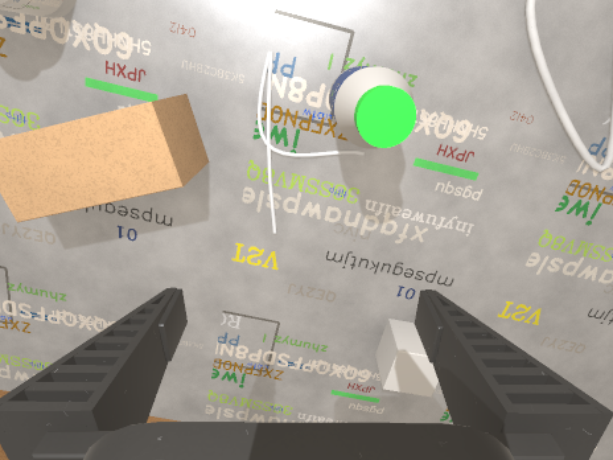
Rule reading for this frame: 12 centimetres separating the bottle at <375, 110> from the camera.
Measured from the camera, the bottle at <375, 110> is 12 centimetres away.
